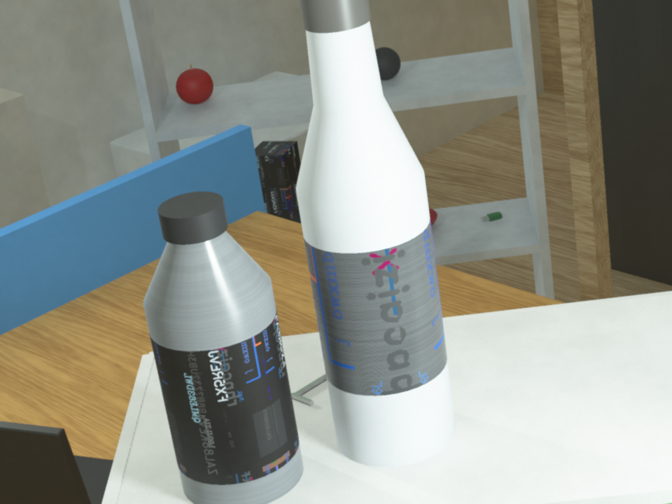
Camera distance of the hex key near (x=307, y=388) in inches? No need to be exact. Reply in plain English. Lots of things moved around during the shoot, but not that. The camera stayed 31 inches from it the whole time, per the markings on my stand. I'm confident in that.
According to the information above, 31 inches.
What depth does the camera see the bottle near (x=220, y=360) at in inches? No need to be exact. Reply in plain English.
It's 26 inches away.
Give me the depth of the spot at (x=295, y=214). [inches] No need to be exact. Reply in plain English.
99 inches from the camera.
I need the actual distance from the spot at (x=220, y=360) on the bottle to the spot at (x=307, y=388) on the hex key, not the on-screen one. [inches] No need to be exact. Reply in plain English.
It comes to 5 inches.
